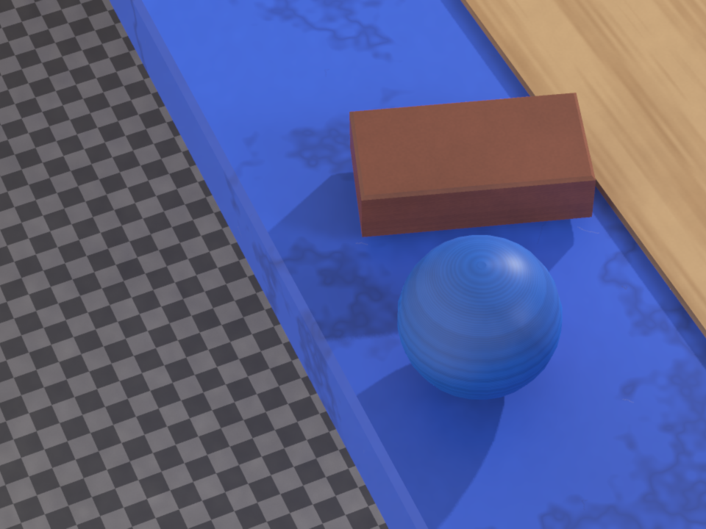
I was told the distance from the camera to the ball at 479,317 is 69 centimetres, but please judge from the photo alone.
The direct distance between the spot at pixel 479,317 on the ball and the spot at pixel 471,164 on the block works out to 6.4 centimetres.
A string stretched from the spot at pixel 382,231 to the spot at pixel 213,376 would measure 90 centimetres.
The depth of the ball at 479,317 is 52.6 centimetres.
